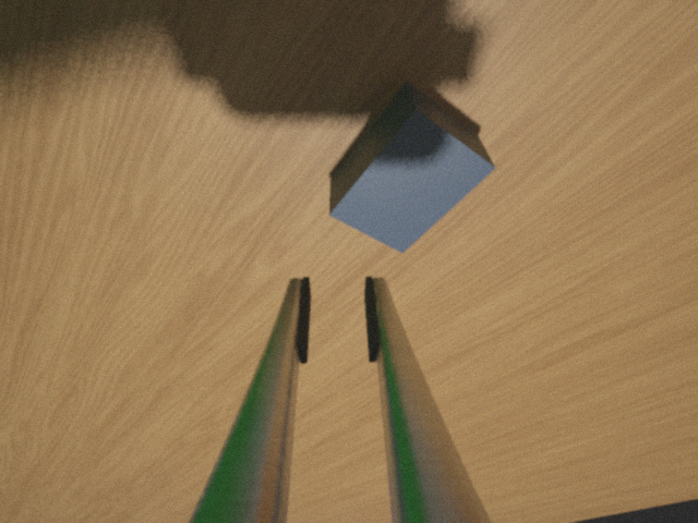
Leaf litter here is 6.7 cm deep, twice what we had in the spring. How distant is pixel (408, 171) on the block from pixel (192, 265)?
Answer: 15 cm.
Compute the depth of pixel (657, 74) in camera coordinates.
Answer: 15.8 cm.
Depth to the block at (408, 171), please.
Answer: 15.7 cm.
